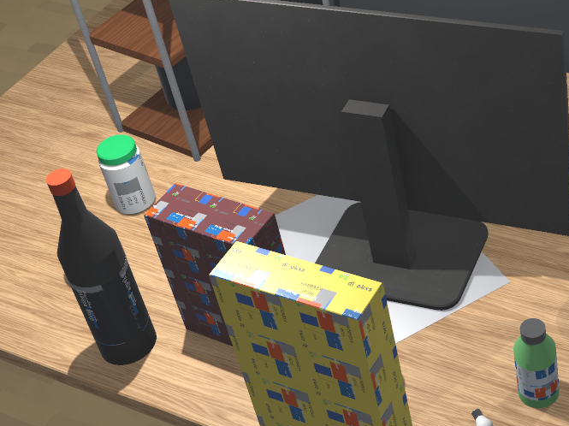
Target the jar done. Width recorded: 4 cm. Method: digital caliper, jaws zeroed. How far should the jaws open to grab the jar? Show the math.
Real span = 4.0 cm (as stated)
So the width is 4.0 cm.
